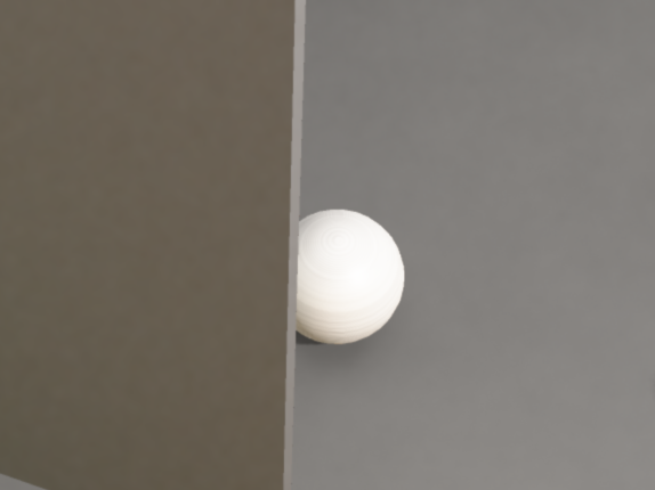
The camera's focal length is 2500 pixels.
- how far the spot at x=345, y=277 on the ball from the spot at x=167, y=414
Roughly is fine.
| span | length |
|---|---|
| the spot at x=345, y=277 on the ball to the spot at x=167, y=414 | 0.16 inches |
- Roughly 8 inches. The 0.16 inches figure must have the wrong number or unit.
